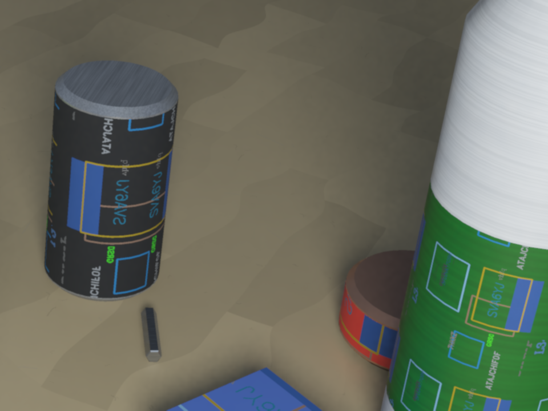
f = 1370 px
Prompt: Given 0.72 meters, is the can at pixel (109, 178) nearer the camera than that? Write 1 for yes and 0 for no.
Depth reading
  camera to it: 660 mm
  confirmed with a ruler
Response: 1

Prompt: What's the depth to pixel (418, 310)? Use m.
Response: 0.565

